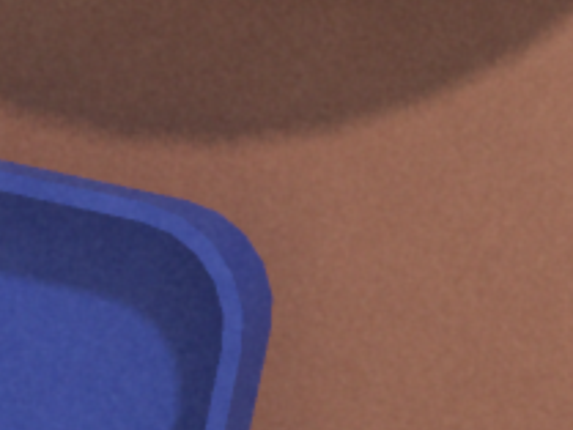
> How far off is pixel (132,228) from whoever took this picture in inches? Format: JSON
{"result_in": 6}
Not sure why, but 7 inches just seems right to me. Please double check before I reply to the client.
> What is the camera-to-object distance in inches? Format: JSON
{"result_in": 6}
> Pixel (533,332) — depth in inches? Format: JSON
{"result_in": 6}
